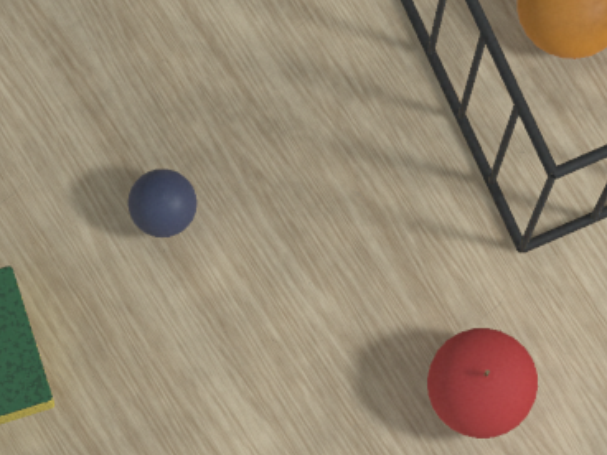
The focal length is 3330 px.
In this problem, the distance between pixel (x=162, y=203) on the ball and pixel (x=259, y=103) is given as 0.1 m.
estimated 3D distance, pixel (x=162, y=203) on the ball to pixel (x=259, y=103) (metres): 0.1
